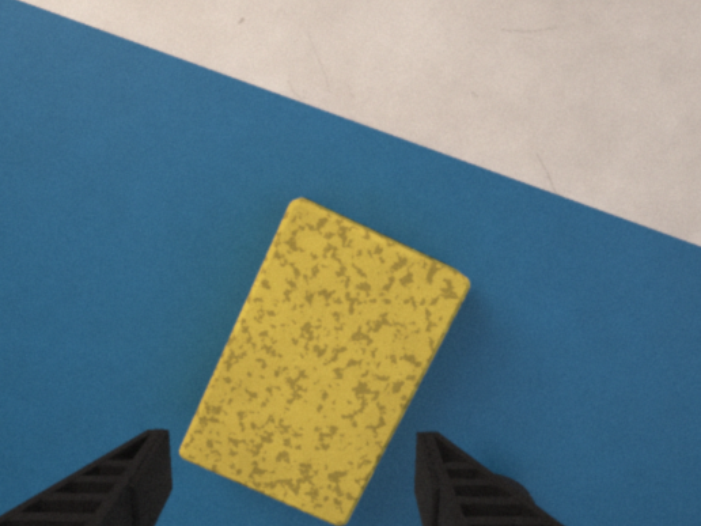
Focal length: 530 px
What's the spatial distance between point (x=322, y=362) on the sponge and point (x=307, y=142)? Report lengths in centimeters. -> About 8.8 cm.
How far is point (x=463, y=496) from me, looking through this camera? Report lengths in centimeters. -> About 10.7 cm.
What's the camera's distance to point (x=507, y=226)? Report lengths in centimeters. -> About 22 cm.
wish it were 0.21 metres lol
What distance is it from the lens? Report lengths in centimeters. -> About 22 cm.
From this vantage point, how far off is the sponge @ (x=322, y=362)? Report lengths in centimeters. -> About 20.1 cm.
